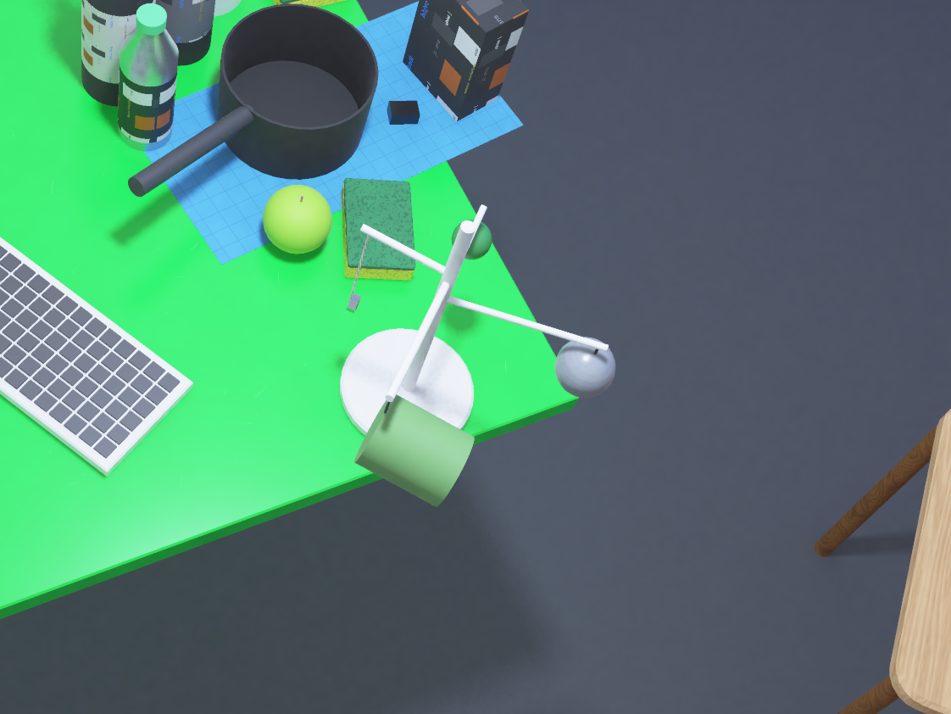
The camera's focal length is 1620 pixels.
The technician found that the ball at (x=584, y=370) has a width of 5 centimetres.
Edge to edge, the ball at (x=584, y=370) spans 5 centimetres.
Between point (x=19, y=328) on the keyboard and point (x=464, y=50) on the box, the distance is 52 centimetres.
